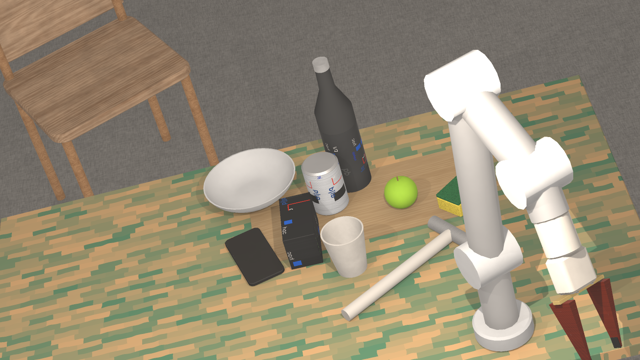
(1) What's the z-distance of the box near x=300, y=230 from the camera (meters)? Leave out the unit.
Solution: 3
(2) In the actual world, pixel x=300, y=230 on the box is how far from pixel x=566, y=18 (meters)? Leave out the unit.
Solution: 2.2
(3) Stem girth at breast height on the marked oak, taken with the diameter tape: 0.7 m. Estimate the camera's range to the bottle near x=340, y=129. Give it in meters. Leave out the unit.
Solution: 3.1
